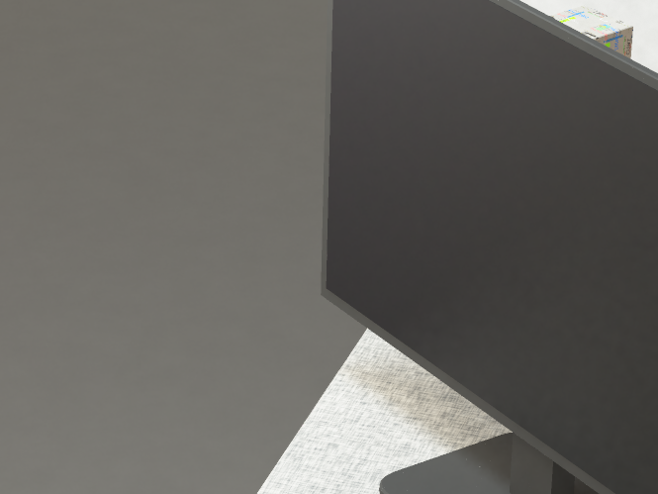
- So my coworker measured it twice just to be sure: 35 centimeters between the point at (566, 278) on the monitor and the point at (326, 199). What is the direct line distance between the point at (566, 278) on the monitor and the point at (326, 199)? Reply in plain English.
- I get 35 centimeters.
